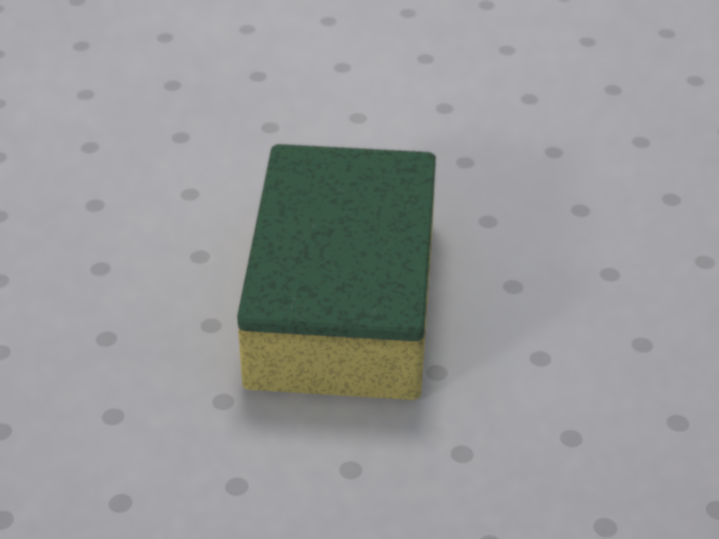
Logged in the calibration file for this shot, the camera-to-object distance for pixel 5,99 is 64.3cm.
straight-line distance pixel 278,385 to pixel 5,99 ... 21.6cm
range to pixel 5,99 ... 64.3cm
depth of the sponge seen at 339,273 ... 50.8cm
